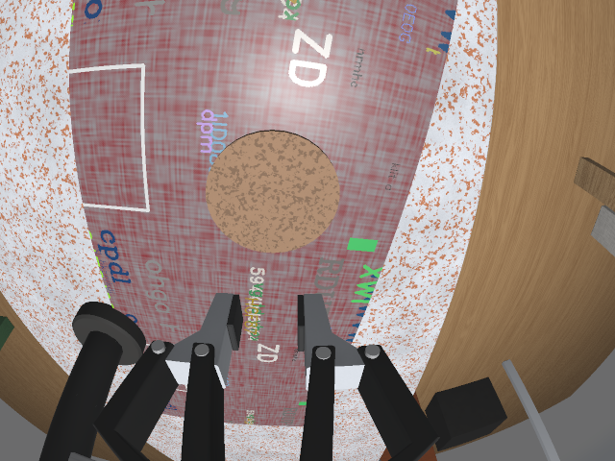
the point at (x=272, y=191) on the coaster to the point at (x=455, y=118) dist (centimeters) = 14.2
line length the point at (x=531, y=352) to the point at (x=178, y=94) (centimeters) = 271.3
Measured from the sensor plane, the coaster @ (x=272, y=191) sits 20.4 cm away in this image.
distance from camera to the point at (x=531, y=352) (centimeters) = 179.8
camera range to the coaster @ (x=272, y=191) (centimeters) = 20.4
